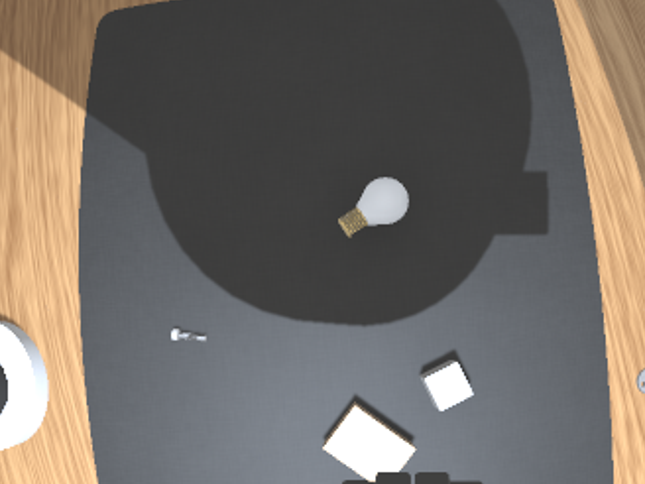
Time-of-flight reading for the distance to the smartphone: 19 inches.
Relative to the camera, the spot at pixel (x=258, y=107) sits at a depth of 15 inches.
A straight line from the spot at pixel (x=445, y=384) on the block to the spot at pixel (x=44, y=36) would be 16 inches long.
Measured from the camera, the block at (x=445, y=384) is 12 inches away.
